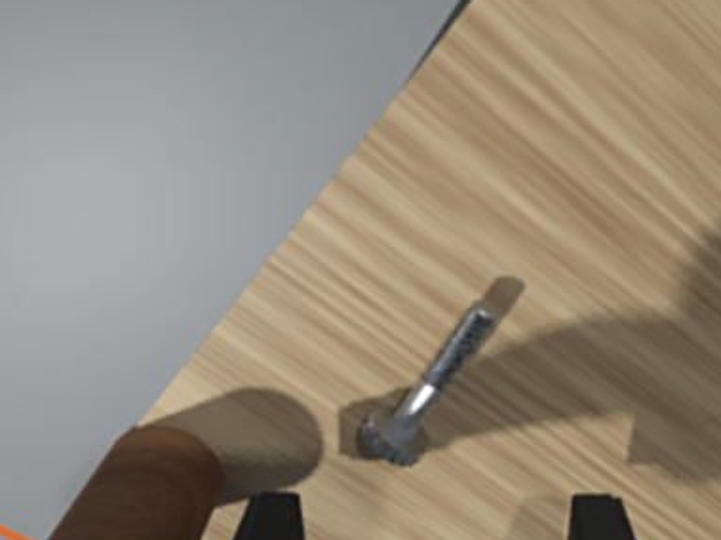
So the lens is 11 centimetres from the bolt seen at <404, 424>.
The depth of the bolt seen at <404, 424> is 11 centimetres.
